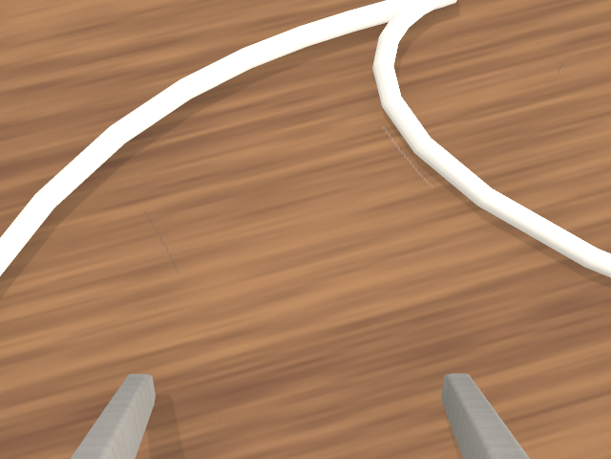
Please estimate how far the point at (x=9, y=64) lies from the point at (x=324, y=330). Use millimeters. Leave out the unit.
137
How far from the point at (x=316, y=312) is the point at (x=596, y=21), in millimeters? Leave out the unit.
138
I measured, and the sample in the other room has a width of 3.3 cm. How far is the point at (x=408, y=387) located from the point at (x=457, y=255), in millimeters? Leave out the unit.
43
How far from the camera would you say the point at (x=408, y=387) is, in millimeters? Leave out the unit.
135
